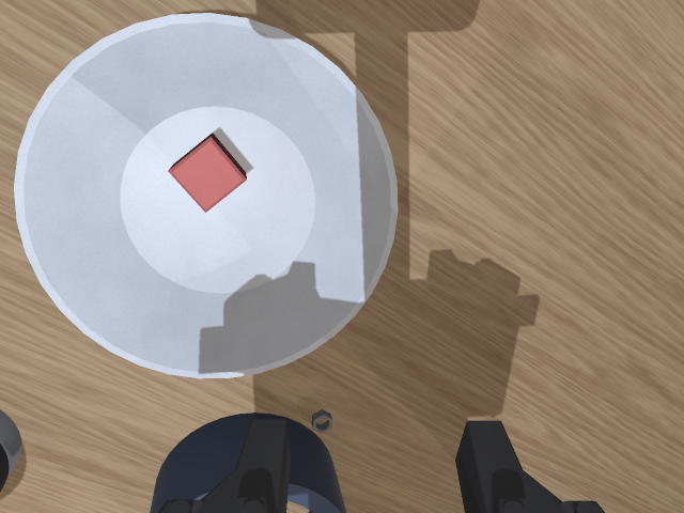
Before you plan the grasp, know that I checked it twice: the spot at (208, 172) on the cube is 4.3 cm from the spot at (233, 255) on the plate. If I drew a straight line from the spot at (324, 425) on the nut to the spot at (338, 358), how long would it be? Around 3.6 cm
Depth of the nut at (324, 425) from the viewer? Around 25.2 cm
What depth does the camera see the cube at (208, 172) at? Around 18.4 cm
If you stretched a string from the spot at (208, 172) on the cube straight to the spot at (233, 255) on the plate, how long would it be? 4.3 cm
